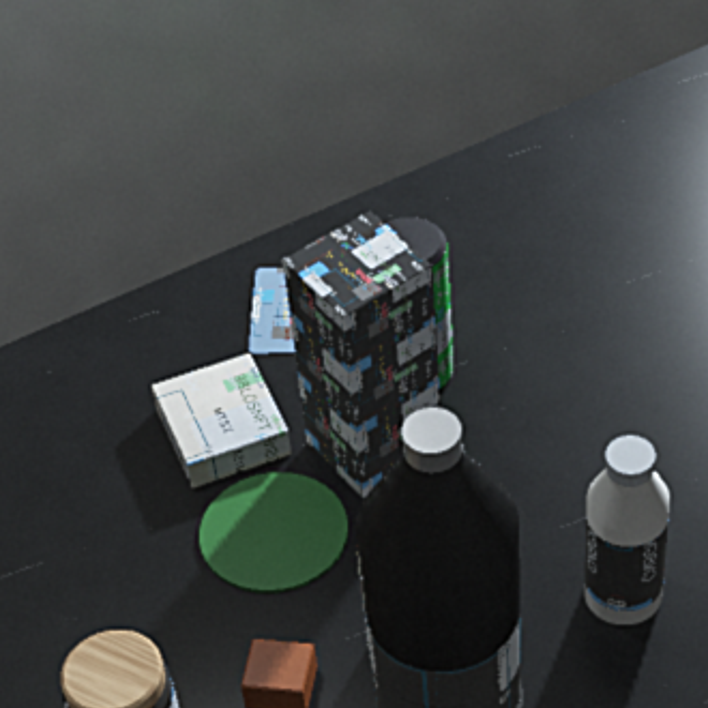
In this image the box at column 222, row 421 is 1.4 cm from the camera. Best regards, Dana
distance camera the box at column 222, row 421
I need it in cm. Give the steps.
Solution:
1.4 cm can't be right, so I'll go by the picture.
Physical span ~ 7.2 cm
Endpoints: (171, 437), (270, 403)
Span in the image = sqrt((270 - 171)**2 + (437 - 403)**2) = 105 px
Focal length ~ 2030 px
Distance from the camera = focal length * physical span / span in the image = 2030 * 7.2 / 105 = 139.2 cm
